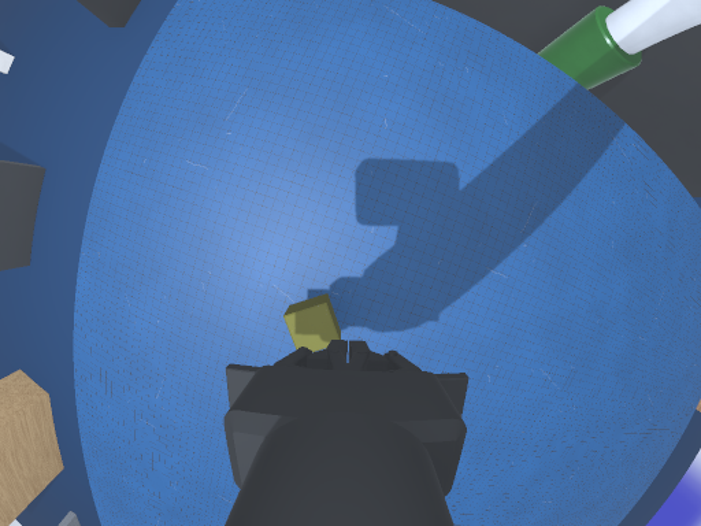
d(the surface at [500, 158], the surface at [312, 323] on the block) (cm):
21
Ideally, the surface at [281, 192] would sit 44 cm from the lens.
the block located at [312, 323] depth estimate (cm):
21
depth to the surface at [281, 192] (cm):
23
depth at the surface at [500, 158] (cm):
24
